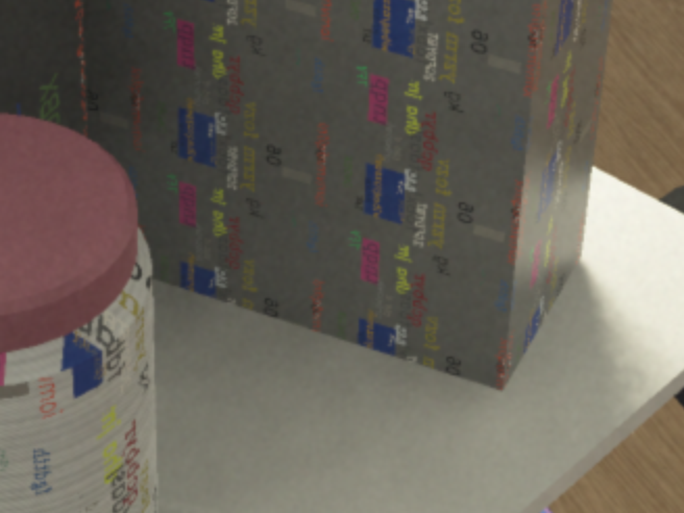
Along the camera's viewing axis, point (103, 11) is 71.2 cm out.
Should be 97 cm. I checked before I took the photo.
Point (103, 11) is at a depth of 97 cm.
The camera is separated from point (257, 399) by 99.8 cm.
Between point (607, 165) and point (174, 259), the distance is 278.8 cm.
